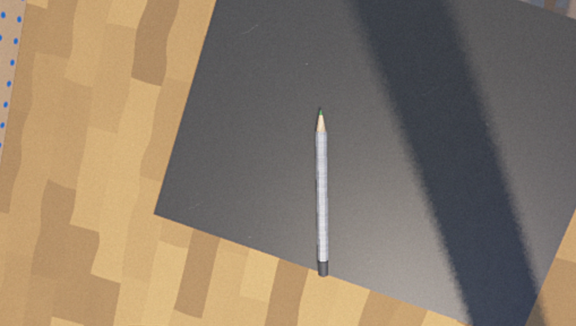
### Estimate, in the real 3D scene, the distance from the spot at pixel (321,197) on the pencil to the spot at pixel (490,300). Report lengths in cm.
17.3 cm.

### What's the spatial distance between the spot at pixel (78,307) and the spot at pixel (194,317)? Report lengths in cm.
10.9 cm.

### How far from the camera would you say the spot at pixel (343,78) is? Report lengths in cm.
37.5 cm.

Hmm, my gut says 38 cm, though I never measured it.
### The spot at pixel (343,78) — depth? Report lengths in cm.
37.5 cm.

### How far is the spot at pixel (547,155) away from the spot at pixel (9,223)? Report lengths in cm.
47.7 cm.

